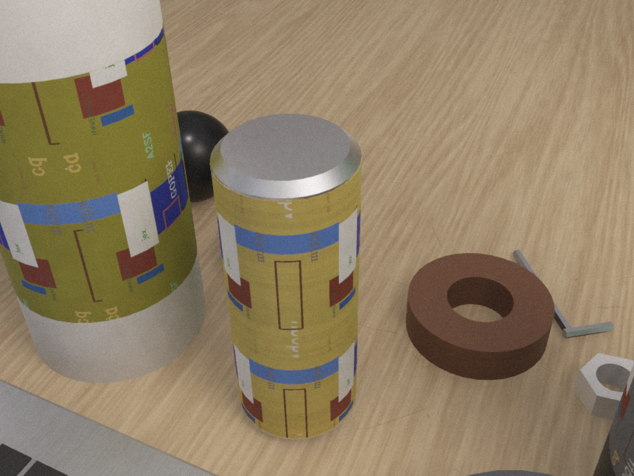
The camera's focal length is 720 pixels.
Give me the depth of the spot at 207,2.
0.731 meters
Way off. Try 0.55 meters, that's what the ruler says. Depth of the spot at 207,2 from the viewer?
0.55 meters
